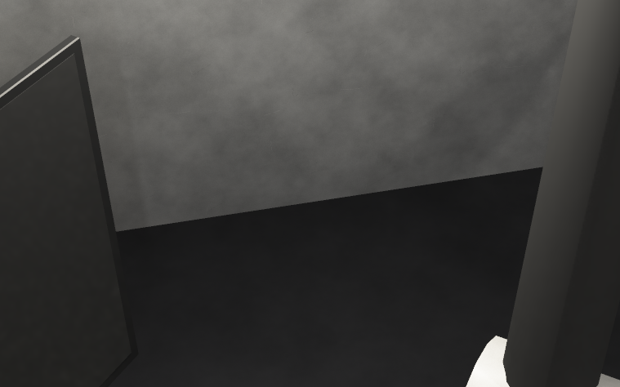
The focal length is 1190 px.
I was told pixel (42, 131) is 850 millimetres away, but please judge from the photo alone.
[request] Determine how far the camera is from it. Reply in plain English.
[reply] That's 859 millimetres.
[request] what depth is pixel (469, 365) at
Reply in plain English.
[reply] Its depth is about 1213 millimetres.
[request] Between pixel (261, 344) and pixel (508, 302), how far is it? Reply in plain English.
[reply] Somewhere around 271 millimetres.
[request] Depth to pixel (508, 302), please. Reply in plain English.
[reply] It's about 1280 millimetres away.
